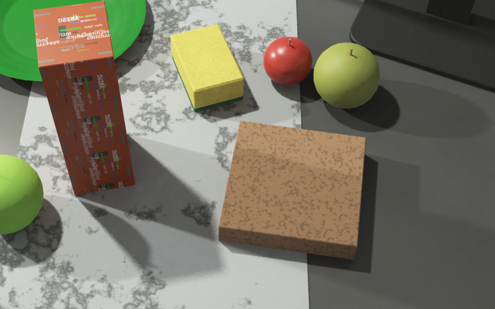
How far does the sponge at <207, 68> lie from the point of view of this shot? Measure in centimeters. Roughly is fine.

95 cm or so.

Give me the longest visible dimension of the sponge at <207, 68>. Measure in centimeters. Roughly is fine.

My estimate is 10 cm.

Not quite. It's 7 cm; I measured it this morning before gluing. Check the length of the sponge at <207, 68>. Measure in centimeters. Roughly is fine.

From what you told me, 7 cm.

